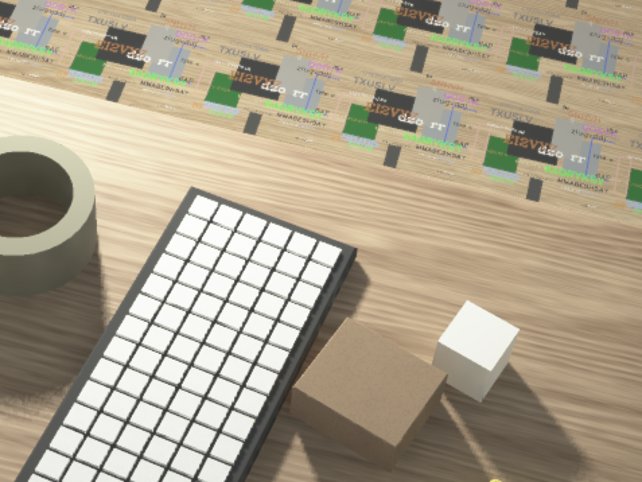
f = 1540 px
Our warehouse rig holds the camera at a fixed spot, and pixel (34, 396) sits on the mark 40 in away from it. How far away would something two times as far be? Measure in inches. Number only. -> 80
